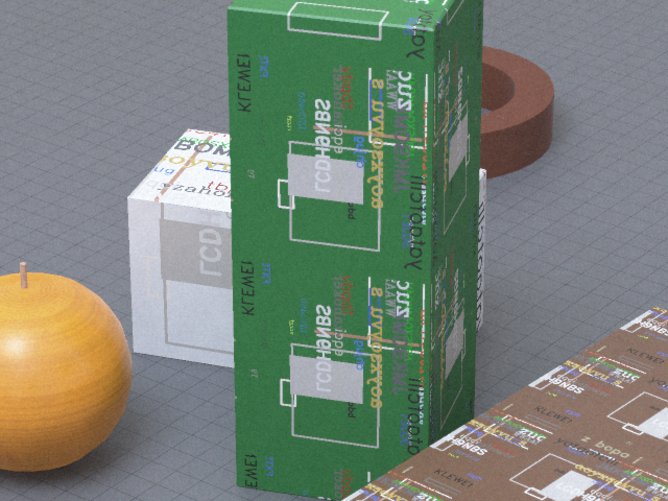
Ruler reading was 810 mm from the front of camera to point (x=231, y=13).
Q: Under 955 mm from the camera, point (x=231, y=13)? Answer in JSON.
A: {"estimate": true}
